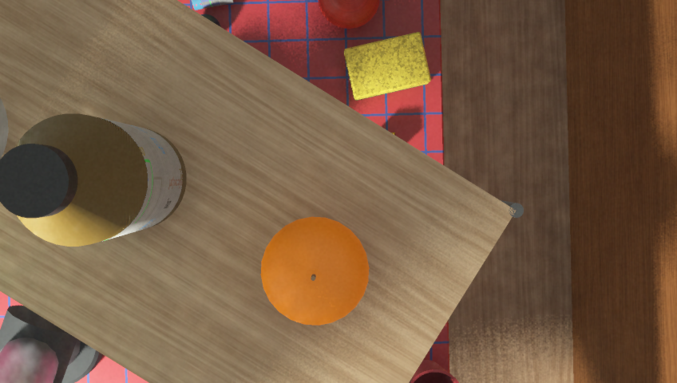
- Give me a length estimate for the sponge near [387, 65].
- approximately 0.096 meters
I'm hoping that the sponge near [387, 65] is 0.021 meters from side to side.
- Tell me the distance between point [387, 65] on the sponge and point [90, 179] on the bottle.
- approximately 0.76 meters
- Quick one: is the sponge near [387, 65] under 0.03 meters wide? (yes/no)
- no
